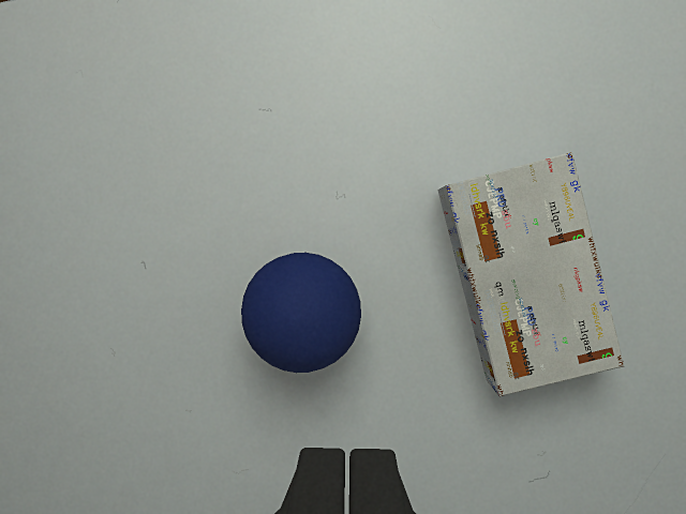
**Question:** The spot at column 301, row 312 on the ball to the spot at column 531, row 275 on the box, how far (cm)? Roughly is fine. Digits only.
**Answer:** 11

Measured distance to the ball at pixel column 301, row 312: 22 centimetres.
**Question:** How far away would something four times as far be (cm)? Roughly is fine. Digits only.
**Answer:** 88

